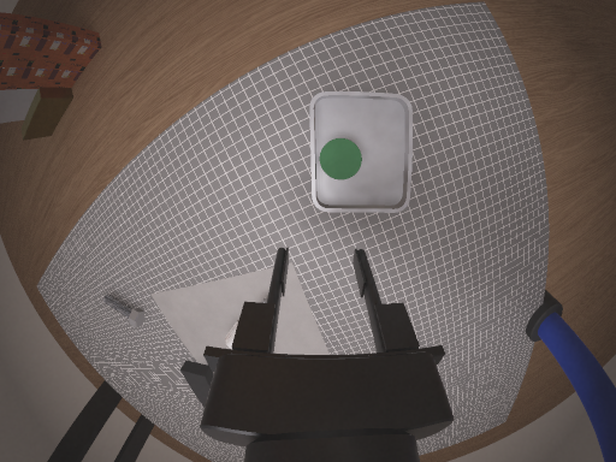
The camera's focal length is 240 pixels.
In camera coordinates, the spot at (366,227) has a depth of 0.26 m.
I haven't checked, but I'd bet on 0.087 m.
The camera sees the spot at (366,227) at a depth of 0.26 m.
